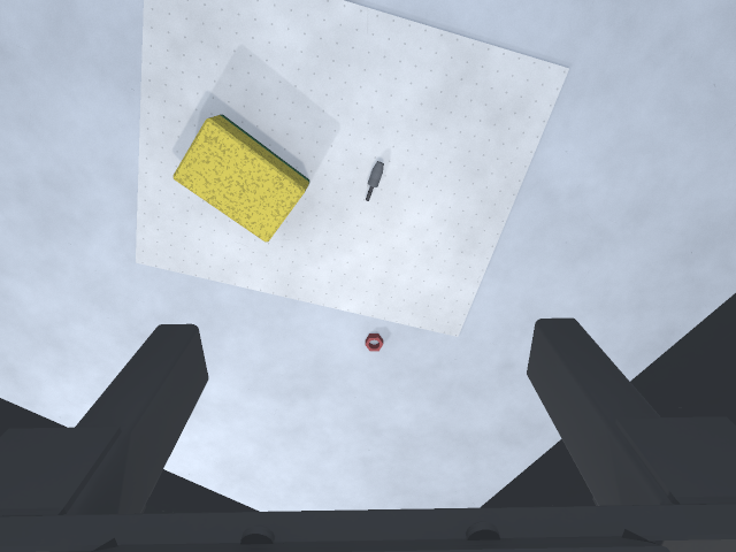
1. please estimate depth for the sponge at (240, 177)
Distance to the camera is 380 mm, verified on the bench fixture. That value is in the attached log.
380 mm
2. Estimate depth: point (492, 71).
376 mm
